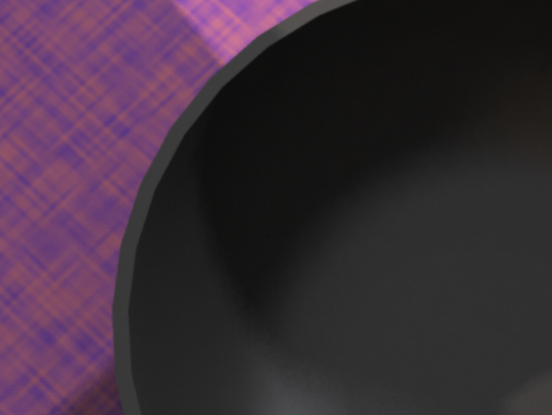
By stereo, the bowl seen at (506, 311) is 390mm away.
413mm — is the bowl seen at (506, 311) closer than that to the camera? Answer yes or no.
Yes.
